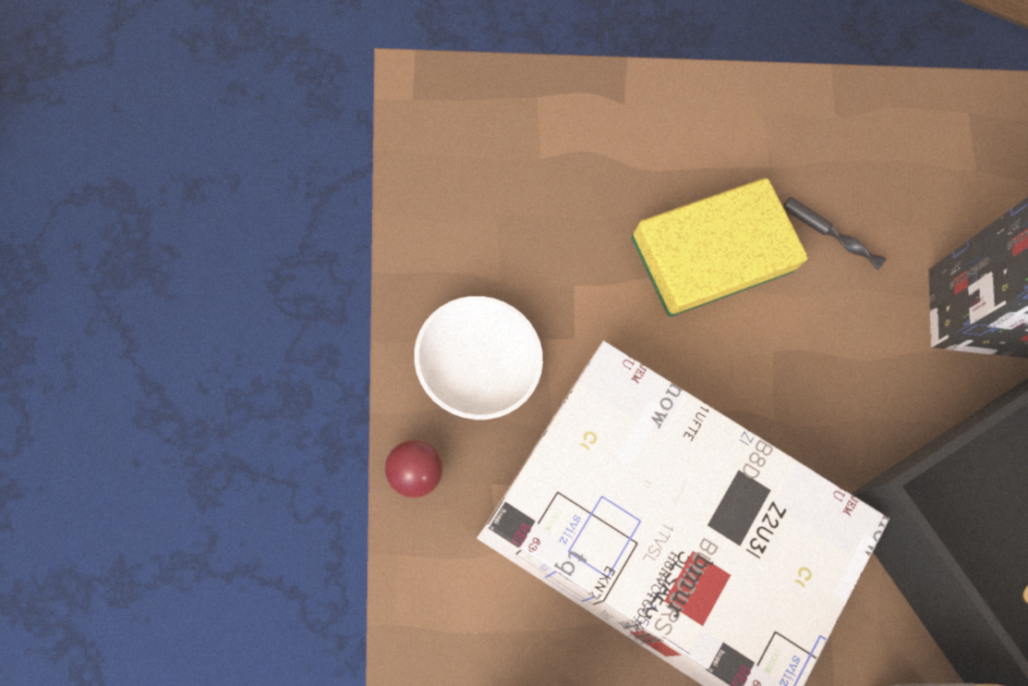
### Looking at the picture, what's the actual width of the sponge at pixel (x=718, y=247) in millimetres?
74 millimetres

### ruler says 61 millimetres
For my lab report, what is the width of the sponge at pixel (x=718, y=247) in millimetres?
61 millimetres

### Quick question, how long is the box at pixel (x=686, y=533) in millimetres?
181 millimetres

